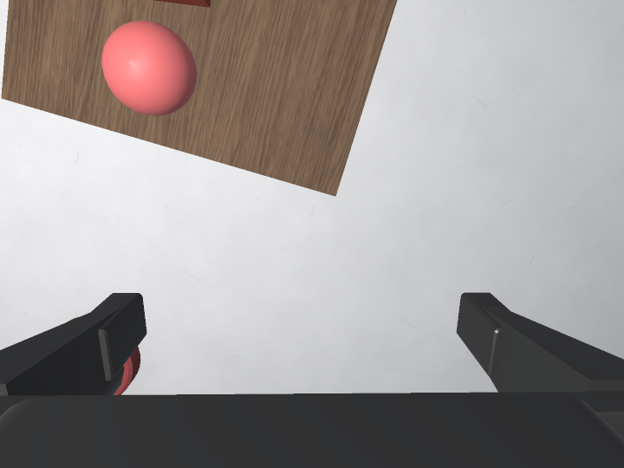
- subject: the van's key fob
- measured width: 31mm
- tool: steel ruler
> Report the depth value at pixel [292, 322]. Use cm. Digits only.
38.7
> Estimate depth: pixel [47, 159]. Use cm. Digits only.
34.5
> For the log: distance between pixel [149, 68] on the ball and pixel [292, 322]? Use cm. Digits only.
25.5
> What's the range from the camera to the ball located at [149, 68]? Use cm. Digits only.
26.4
